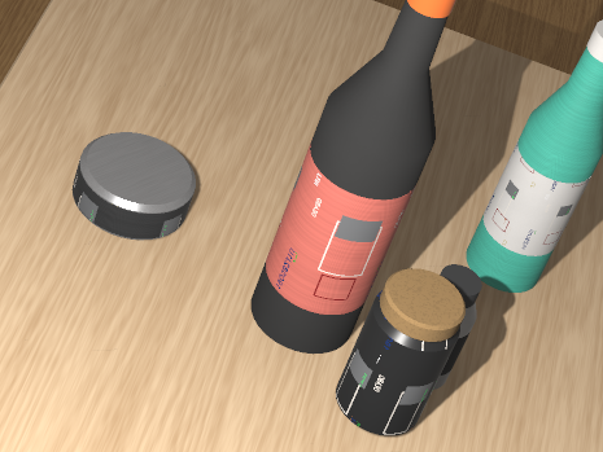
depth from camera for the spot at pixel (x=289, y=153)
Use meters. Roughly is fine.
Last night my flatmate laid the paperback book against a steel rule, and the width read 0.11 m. 1.52 m.
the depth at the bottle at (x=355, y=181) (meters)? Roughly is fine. 1.26 m.
